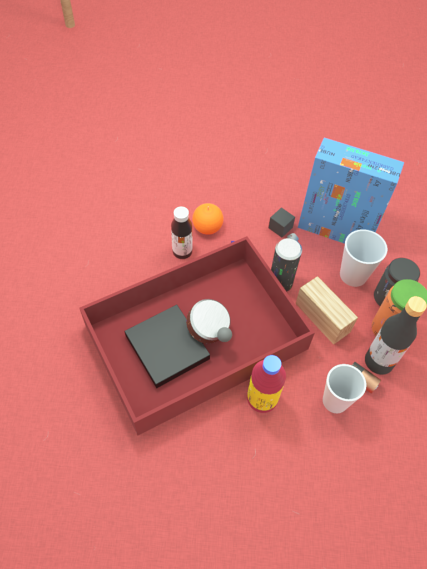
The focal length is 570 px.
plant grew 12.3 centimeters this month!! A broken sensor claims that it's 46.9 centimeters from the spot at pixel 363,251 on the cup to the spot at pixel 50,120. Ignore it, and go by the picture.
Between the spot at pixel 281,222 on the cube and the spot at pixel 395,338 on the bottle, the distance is 39.2 centimeters.
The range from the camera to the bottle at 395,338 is 101.3 centimeters.
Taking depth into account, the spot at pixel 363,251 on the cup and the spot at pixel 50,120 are 87.1 centimeters apart.
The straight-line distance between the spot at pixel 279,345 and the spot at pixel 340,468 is 26.3 centimeters.
